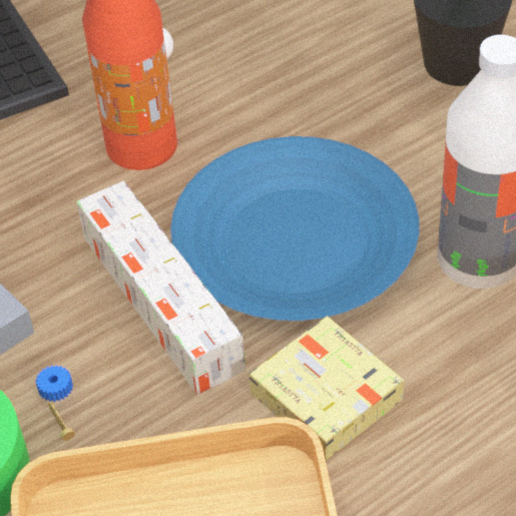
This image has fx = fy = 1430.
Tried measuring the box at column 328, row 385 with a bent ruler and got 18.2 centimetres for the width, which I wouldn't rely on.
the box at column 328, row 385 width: 8.5 centimetres
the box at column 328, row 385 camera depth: 102.4 centimetres
